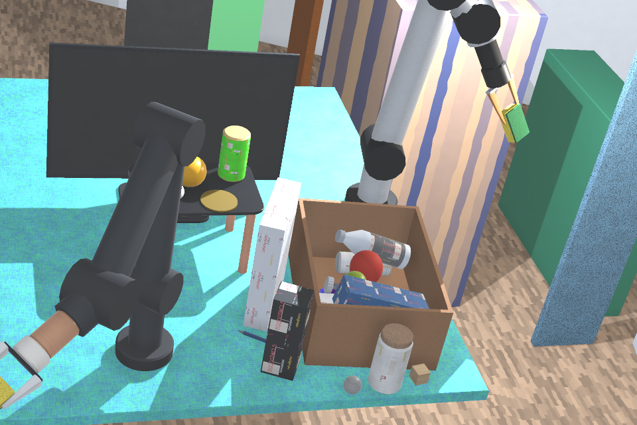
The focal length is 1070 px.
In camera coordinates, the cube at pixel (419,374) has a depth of 2.33 meters.
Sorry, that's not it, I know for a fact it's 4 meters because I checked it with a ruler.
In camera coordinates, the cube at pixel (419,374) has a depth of 4 meters.
